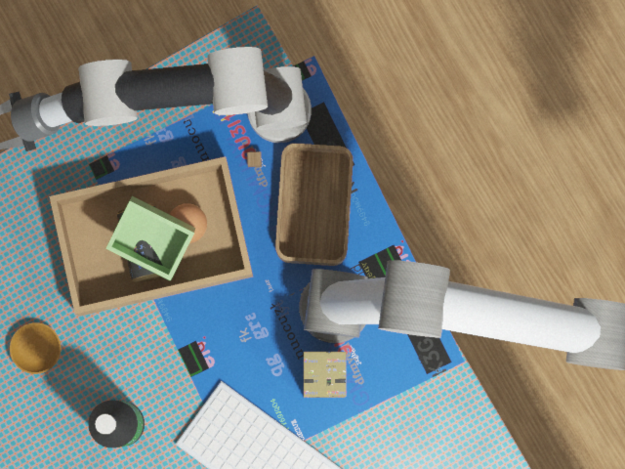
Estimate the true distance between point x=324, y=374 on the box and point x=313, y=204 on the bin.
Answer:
0.35 m
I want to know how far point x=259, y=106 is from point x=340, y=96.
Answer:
1.3 m
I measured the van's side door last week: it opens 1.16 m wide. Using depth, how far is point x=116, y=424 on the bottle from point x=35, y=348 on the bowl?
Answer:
0.33 m
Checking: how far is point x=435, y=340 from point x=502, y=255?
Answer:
0.95 m
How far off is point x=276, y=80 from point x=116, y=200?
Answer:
0.4 m
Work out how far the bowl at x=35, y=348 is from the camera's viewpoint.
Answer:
3.5 m
